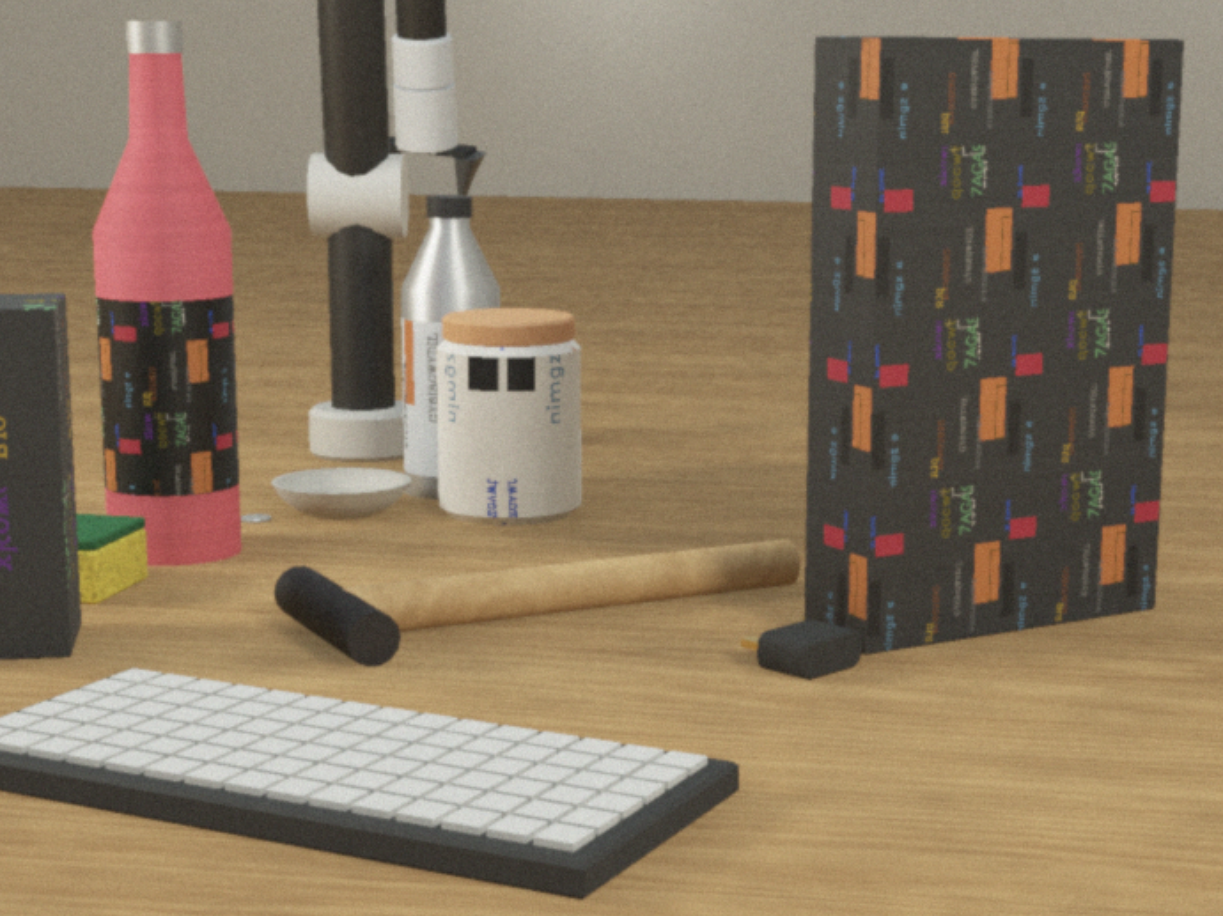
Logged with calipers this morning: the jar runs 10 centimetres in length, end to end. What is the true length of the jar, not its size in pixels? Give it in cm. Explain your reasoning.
Actual span ≈ 10.0 cm (your figure)
So the length is 10.0 cm.
